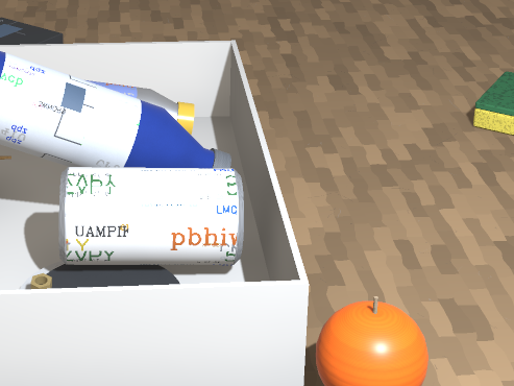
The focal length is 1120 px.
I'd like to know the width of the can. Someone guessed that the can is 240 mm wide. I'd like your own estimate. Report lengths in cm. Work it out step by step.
Distance from the camera ≈ 74.8 cm
Opposite edges: (151, 168), (151, 264)
Apparent span = 264 - 168 = 96 px
Actual span = distance from the camera · apparent span / focal length = 74.8 · 96 / 1120 = 6.4 cm
